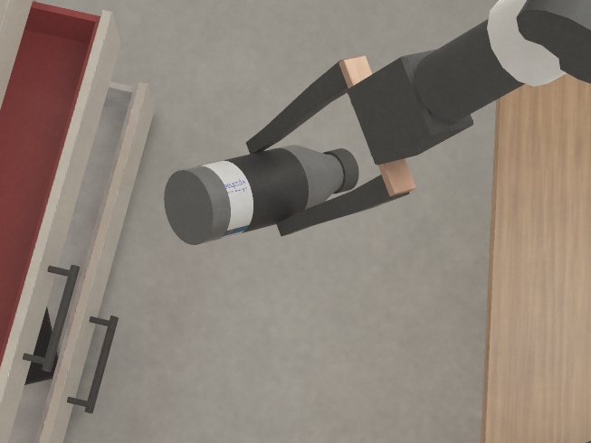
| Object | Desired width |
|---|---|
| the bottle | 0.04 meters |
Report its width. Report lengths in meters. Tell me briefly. The true width of the bottle is 0.05 meters.
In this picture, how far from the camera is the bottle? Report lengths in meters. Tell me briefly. The bottle sits 1.3 meters from the camera.
